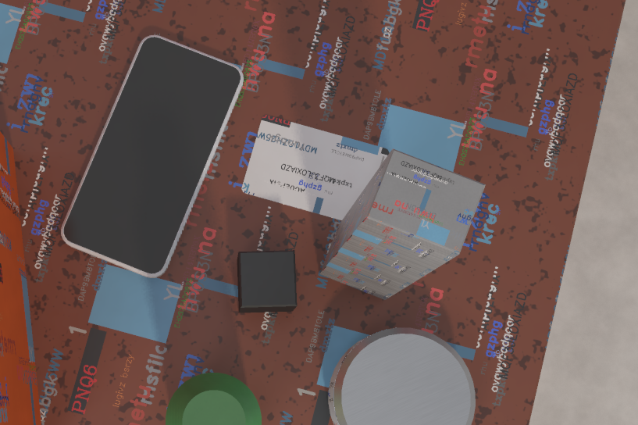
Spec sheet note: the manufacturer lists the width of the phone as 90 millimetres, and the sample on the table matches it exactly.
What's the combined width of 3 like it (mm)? 270 millimetres
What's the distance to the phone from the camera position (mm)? approx. 763 millimetres
